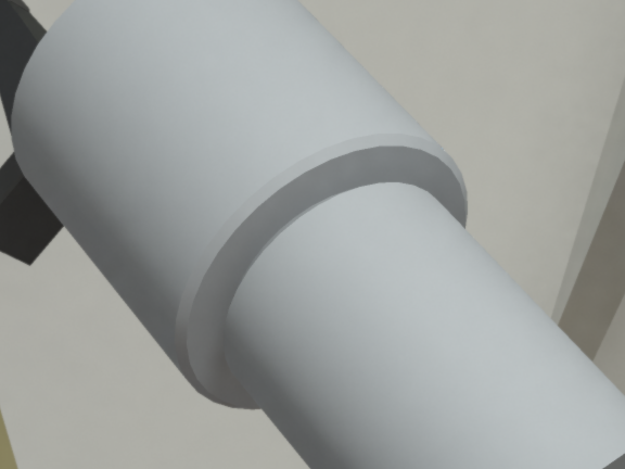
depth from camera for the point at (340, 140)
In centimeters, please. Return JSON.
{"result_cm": 42}
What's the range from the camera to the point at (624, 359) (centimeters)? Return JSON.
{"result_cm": 75.5}
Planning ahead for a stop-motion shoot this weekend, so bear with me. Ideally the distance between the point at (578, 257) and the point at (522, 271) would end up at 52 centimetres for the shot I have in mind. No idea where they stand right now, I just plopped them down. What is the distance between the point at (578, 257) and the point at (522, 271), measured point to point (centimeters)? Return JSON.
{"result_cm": 10.2}
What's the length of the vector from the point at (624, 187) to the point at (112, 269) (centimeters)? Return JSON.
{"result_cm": 16.5}
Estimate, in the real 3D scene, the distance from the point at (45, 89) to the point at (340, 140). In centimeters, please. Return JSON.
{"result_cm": 6}
